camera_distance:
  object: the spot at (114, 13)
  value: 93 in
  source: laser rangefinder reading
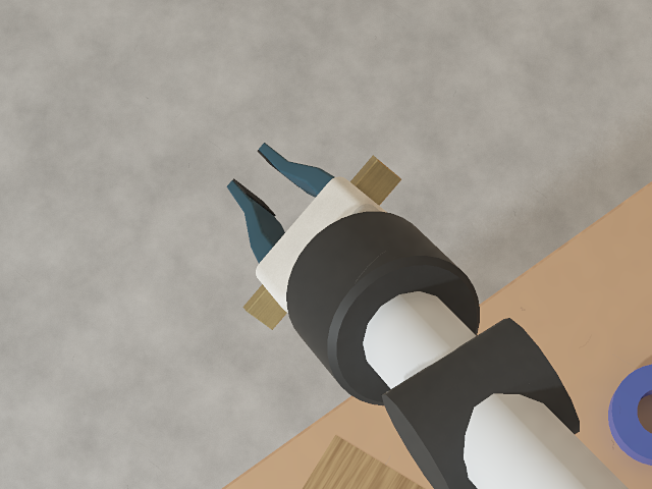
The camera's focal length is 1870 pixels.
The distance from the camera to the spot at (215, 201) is 90 in.
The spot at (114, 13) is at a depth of 93 in.
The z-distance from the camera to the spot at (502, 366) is 30 in.
